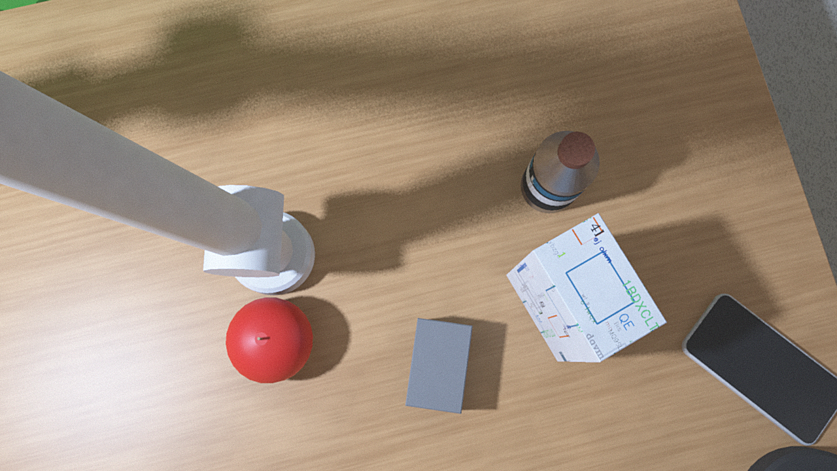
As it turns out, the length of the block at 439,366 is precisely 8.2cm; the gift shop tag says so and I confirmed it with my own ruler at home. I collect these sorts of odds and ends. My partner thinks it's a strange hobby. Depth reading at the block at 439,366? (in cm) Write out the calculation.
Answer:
Physical size ≈ 8.2 cm (as stated)
Edges: (433, 409), (445, 321)
Size in the image = √((445 − 433)² + (409 − 321)²) = 89 px
Focal length ≈ 700 px
Distance = focal length × physical size / size in the image = 700 × 8.2 / 89 = 64.5 cm
